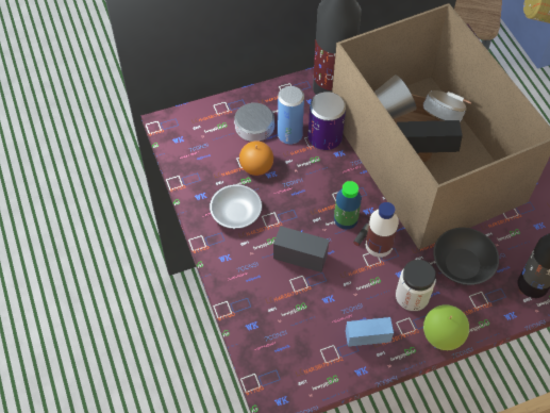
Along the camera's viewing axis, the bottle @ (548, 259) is 144 centimeters out.
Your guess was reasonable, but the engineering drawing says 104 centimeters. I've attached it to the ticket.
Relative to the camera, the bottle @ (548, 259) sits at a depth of 104 centimeters.
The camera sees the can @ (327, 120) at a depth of 120 centimeters.
